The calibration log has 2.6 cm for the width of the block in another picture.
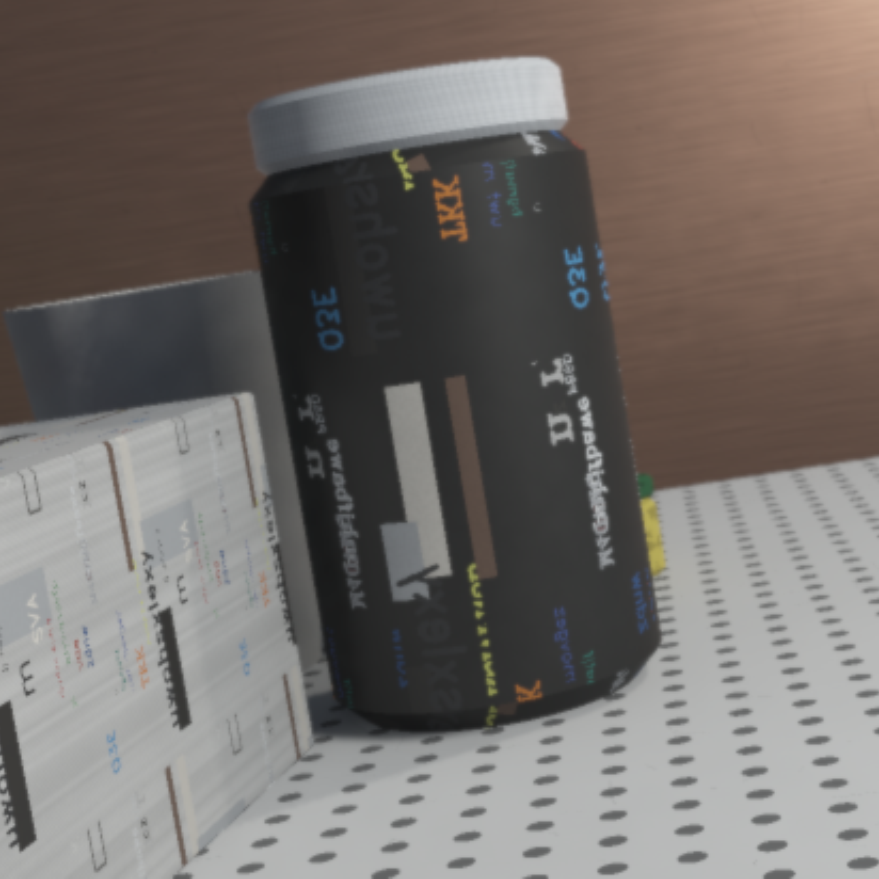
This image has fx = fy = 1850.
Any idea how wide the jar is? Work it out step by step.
Depth: about 38.7 cm
Opposite edges: (287, 426), (620, 370)
Size in the image = sqrt((620 - 287)^2 + (426 - 370)^2) = 338 px
True size = depth * size in the image / focal length = 38.7 * 338 / 1850 = 7.1 cm
